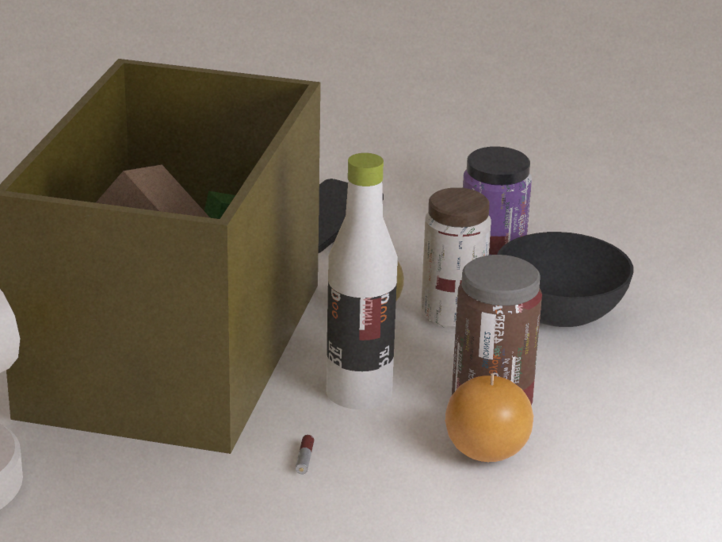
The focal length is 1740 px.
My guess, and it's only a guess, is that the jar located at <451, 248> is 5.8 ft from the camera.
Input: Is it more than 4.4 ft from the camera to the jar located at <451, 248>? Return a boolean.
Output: True
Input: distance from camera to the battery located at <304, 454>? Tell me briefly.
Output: Close to 4.8 ft.
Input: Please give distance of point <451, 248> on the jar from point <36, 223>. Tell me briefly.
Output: Roughly 1.3 ft in a straight line.
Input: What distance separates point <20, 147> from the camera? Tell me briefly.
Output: About 6.6 ft from the camera.
